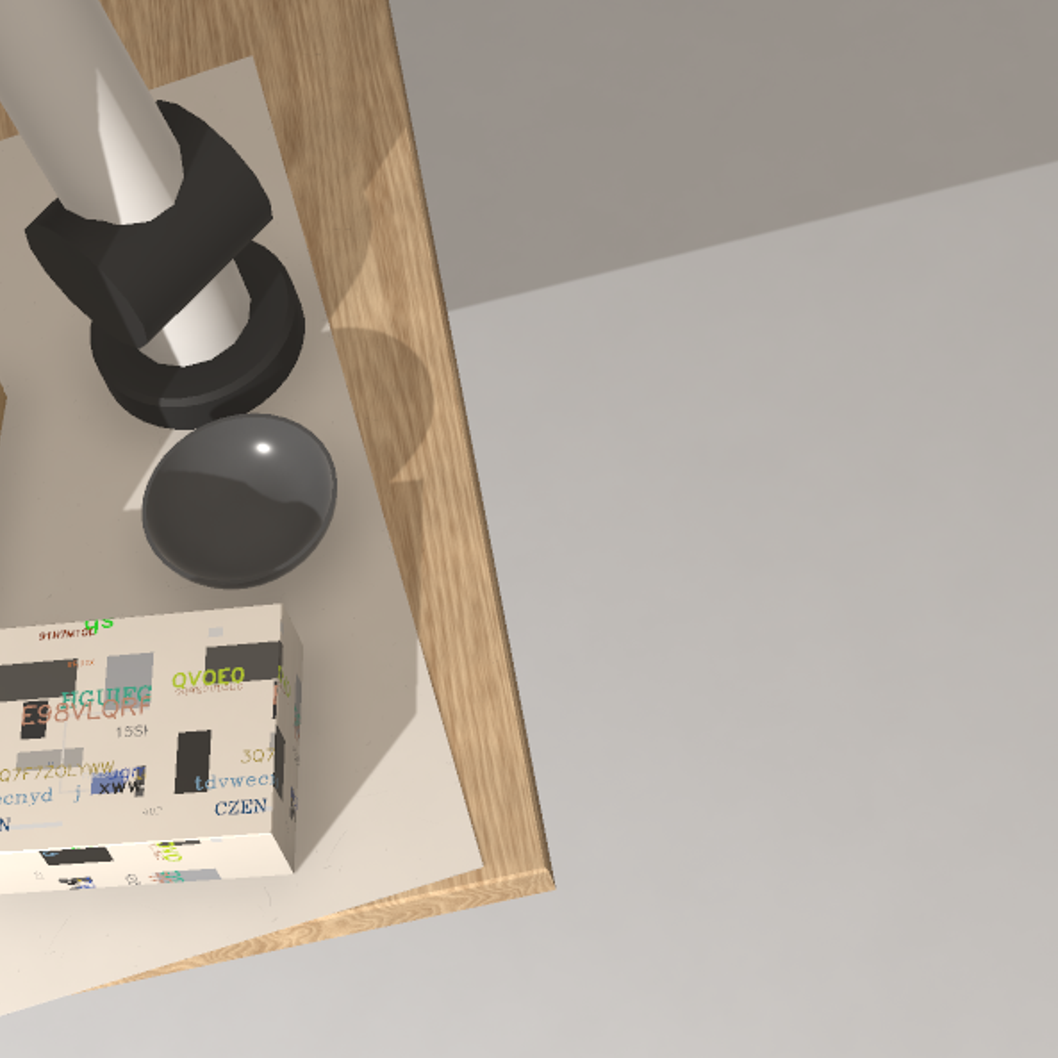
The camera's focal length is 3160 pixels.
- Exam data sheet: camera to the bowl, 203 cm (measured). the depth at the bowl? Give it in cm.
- You said it's 203 cm.
